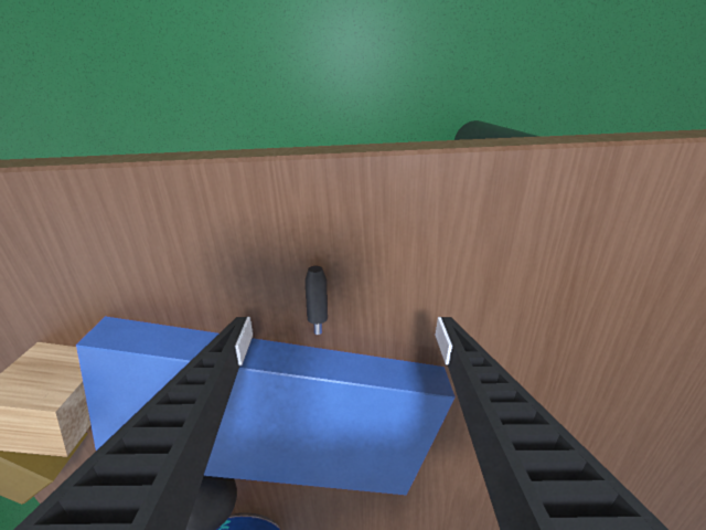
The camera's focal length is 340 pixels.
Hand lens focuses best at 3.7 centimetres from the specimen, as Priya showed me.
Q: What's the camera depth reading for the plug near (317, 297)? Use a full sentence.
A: The depth at the plug near (317, 297) is 19 centimetres.
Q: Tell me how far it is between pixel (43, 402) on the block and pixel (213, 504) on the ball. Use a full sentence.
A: As the crow flies, pixel (43, 402) on the block to pixel (213, 504) on the ball is 13.1 centimetres.
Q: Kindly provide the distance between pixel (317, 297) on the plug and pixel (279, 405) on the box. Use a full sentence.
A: Taking depth into account, pixel (317, 297) on the plug and pixel (279, 405) on the box are 7.3 centimetres apart.
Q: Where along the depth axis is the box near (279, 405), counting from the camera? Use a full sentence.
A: The z-distance from the camera to the box near (279, 405) is 20.7 centimetres.
